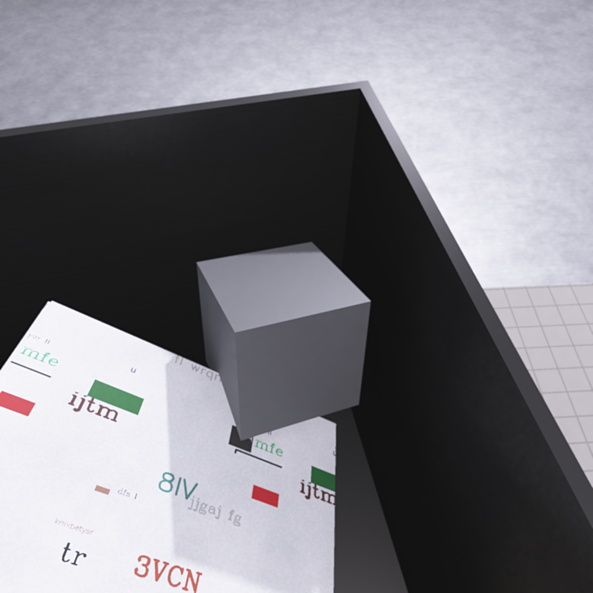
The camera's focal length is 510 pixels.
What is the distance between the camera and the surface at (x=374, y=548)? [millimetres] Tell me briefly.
Around 309 mm.
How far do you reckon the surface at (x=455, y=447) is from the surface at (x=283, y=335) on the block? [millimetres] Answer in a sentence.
My estimate is 76 mm.
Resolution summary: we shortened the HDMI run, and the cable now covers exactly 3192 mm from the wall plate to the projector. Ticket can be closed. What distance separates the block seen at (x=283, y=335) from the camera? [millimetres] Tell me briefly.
Roughly 165 mm.
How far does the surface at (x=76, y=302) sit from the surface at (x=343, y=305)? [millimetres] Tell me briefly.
~175 mm
